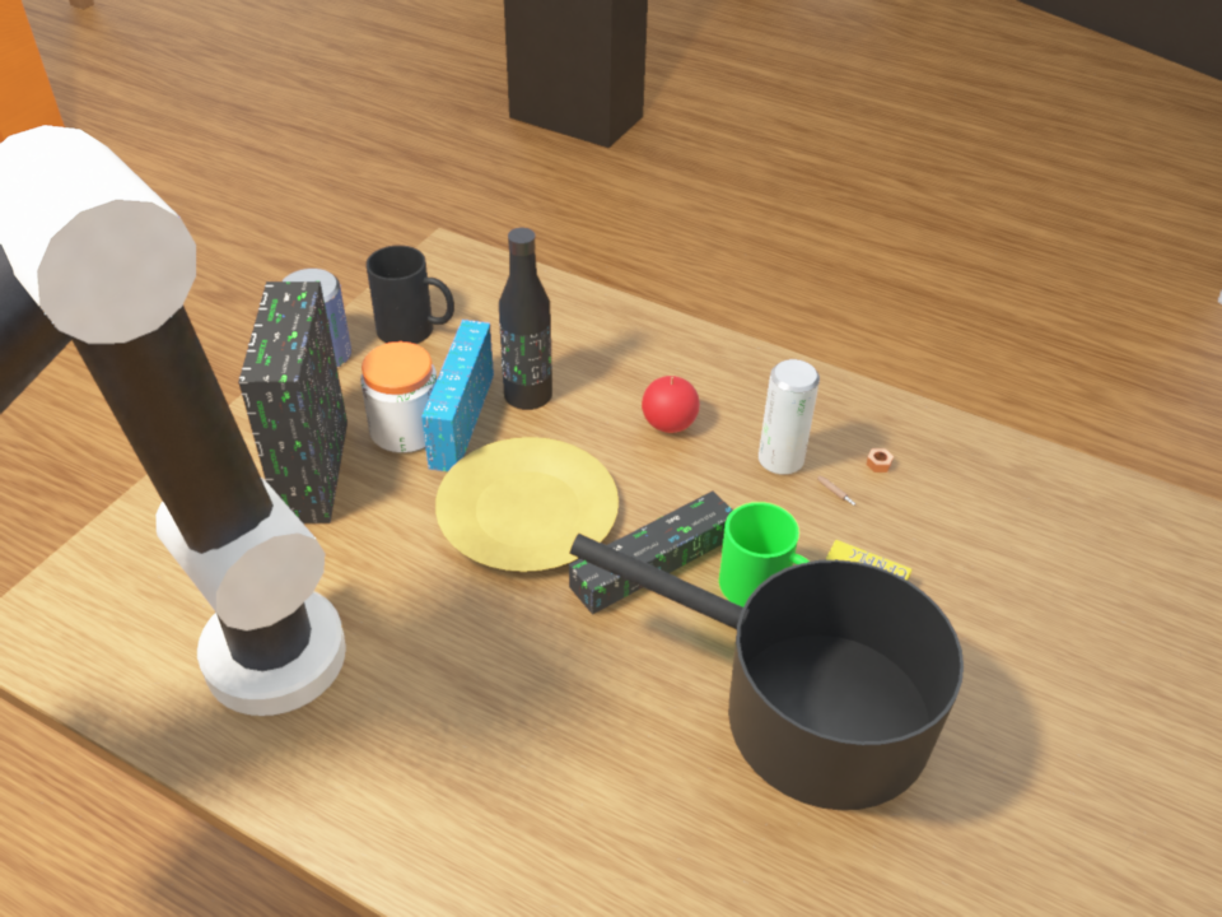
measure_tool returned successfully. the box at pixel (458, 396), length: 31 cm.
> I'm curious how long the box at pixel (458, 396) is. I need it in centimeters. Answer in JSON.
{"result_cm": 31}
